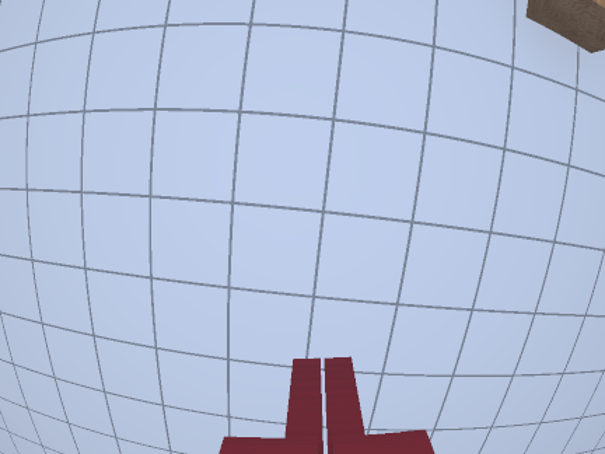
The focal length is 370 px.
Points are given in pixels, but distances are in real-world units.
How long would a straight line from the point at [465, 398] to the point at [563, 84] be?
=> 8.2 in
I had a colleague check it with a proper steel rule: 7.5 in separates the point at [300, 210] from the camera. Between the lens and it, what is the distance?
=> 7.5 in
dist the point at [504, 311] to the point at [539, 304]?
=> 1 in
